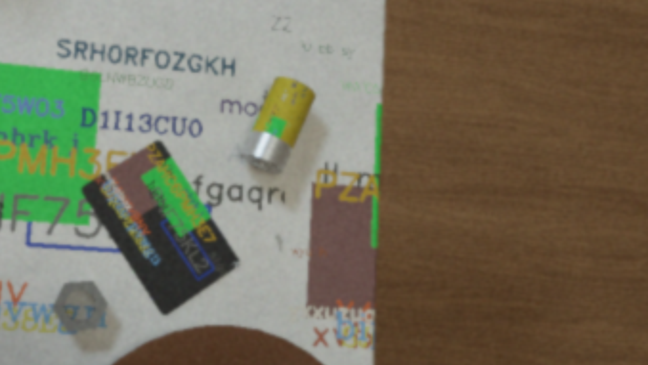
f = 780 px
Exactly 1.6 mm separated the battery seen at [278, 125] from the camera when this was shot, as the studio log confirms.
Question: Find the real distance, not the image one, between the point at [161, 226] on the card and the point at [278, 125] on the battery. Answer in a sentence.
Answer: It comes to 86 mm.

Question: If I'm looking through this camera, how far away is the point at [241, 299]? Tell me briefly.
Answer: About 439 mm.

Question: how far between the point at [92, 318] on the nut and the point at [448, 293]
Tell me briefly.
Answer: approx 1004 mm

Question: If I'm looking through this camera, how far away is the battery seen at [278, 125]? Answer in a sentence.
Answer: It looks closer to 432 mm, so I'd double-check that 1.6 mm.

